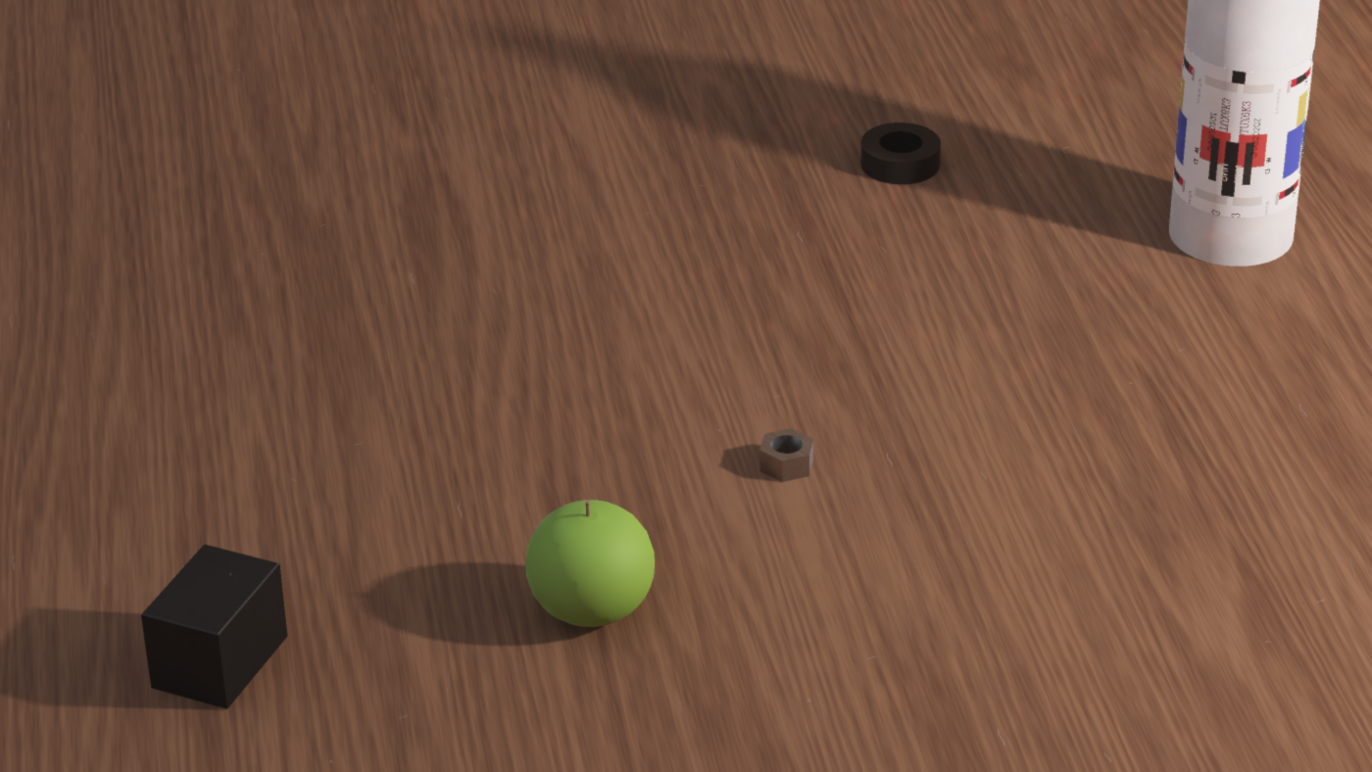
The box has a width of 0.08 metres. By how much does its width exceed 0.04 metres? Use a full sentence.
It works out to 0.04 metres.
